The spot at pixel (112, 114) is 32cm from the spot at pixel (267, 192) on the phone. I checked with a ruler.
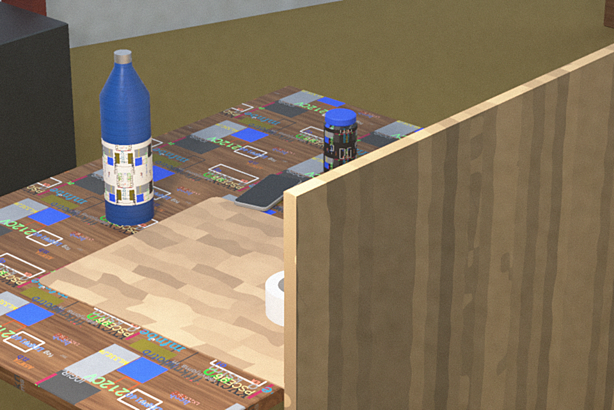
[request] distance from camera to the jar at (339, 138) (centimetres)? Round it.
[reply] 287
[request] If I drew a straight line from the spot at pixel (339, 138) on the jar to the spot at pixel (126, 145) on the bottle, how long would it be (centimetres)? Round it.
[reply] 40
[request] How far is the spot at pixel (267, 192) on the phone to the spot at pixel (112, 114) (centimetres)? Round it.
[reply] 32
